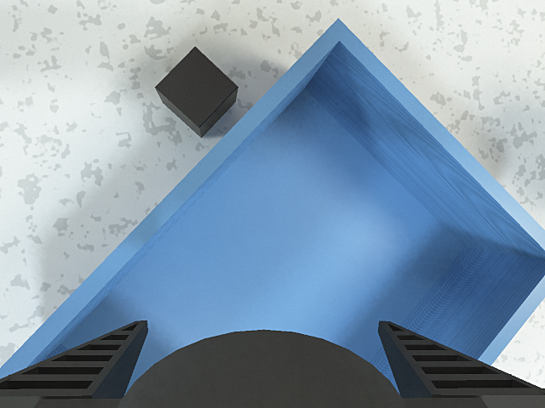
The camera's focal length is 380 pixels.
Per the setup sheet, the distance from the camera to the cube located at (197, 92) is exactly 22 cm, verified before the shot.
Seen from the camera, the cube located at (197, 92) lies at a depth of 22 cm.
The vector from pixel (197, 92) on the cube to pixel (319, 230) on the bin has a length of 12 cm.
